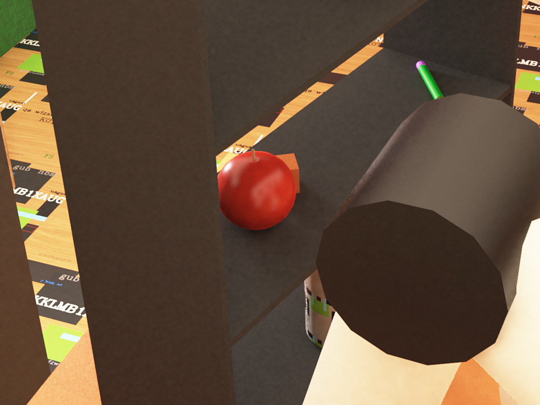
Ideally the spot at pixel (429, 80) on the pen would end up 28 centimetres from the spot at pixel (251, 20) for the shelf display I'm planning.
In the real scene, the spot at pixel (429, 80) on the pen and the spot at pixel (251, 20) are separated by 30.9 centimetres, point to point.
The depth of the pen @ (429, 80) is 122.9 centimetres.
